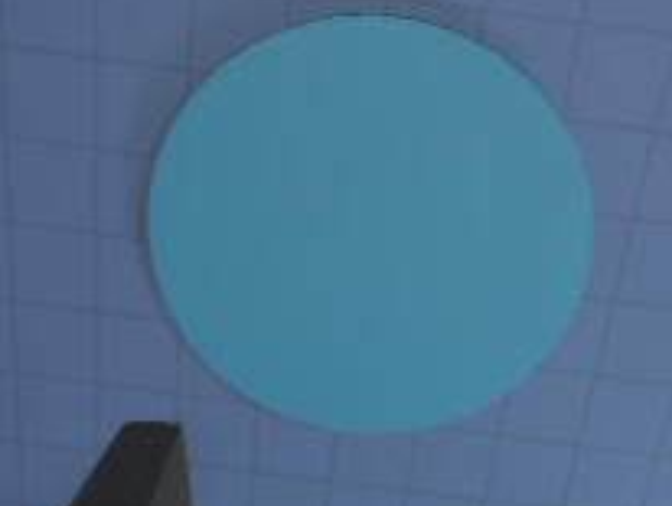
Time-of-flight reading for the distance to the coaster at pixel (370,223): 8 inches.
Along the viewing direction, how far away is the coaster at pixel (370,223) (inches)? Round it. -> In camera coordinates, the coaster at pixel (370,223) has a depth of 8 inches.
